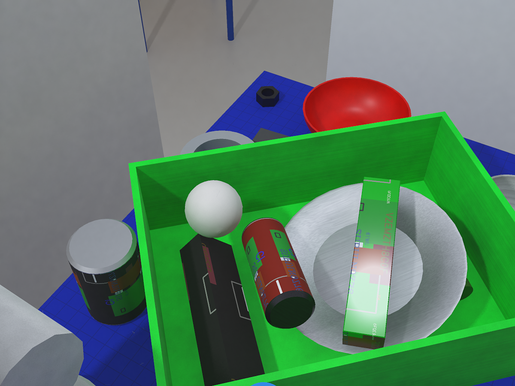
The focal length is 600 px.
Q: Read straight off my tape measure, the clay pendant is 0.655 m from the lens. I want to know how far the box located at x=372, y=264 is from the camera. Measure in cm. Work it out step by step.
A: Physical size: about 19.4 cm
Opposite edges: (362, 347), (380, 178)
Size in the image = sqrt((380 - 362)^2 + (347 - 178)^2) = 170 px
Depth = focal length * physical size / size in the image = 600 * 19.4 / 170 = 68.5 cm
